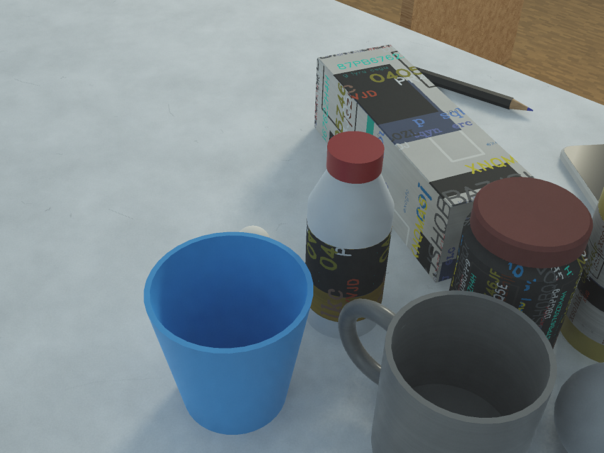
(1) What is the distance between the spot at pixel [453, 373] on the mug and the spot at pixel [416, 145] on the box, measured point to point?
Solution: Somewhere around 159 millimeters.
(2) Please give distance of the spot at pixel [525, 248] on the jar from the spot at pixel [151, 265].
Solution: It's about 248 millimeters.
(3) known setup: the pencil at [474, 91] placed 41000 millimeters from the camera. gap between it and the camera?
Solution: I think there's been a mix-up: it looks like 661 millimeters, not 41000 millimeters.
